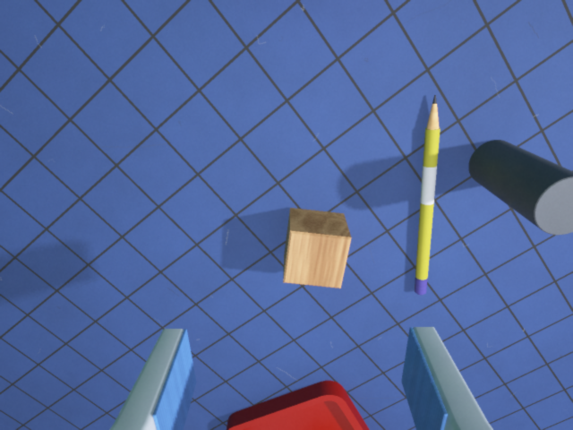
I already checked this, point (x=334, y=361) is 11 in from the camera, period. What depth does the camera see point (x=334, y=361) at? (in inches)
11 in
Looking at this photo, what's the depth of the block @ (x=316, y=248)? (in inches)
~8 in
